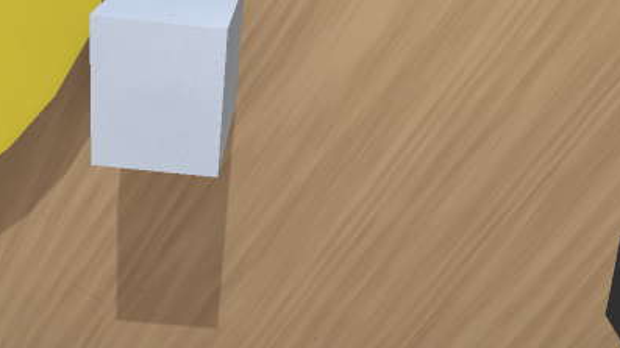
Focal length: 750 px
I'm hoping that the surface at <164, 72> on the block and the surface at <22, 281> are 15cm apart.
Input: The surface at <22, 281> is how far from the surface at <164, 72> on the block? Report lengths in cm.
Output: My estimate is 12.4cm.
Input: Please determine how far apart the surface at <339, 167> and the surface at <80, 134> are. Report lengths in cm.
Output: 8.3cm
